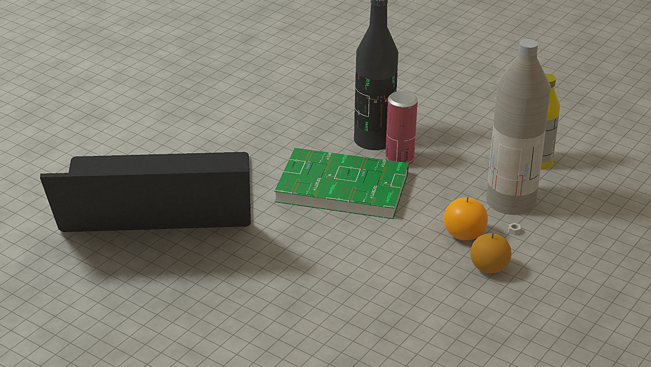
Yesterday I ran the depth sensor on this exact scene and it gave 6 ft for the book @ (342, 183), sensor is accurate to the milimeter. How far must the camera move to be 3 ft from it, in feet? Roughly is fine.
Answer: It works out to 3 ft.
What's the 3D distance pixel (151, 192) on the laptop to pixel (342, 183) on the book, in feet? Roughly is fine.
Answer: It comes to 1 ft.
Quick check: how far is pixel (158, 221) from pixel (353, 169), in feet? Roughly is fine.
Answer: I get 1 ft.
